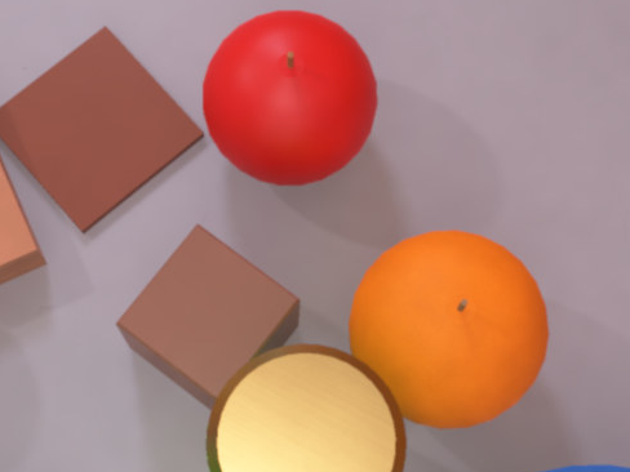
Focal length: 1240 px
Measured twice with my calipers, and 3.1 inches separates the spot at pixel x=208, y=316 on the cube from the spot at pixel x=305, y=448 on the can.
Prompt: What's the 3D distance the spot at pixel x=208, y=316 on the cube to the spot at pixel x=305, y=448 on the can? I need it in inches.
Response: Straight line: 3.1 inches.

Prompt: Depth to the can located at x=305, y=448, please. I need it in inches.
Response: Depth: 12.6 inches.

